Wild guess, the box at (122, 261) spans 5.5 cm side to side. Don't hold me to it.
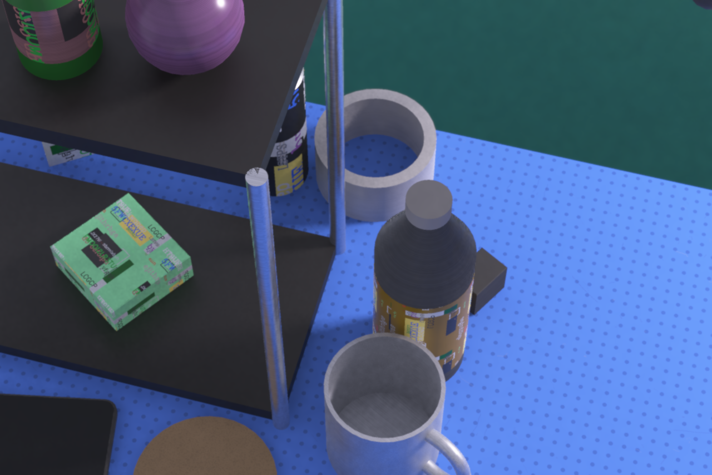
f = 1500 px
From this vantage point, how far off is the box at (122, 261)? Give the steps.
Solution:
True size ≈ 7.7 cm
Edge pixels: (80, 291), (164, 230)
Apparent size = √((164 - 80)² + (291 - 230)²) = 104 px
Distance = focal length × true size / apparent size = 1500 × 7.7 / 104 = 111.1 cm
